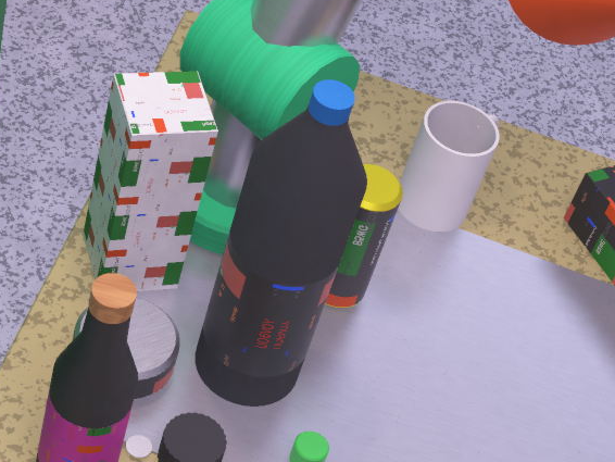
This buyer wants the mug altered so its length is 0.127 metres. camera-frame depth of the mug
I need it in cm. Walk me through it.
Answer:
Physical size ~ 12.1 cm
Opposite edges: (419, 227), (471, 106)
Size in pixels = sqrt((471 - 419)**2 + (227 - 106)**2) = 132 px
Focal length ~ 1650 px
Depth = focal length * physical size / size in pixels = 1650 * 12.1 / 132 = 151.2 cm
